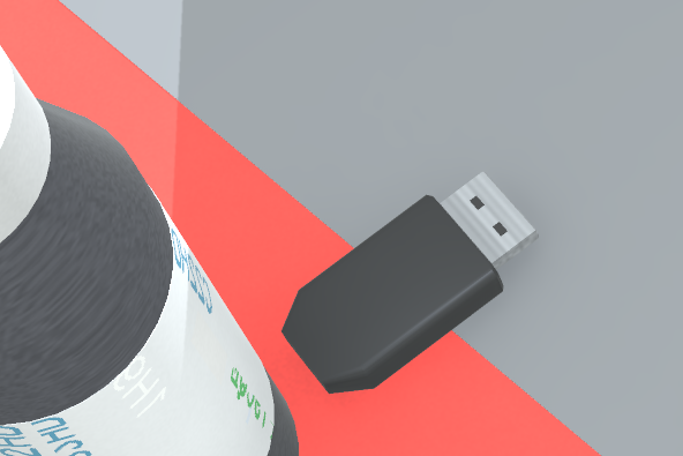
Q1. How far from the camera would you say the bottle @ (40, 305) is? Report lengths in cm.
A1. 34.2 cm

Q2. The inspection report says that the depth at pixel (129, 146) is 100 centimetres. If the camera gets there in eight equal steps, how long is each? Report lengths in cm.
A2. 12.5 cm

